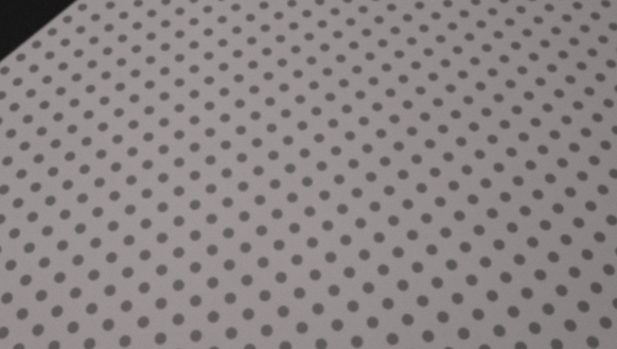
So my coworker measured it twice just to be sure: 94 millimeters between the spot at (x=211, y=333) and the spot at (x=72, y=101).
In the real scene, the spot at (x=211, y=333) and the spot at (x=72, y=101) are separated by 94 millimeters, point to point.
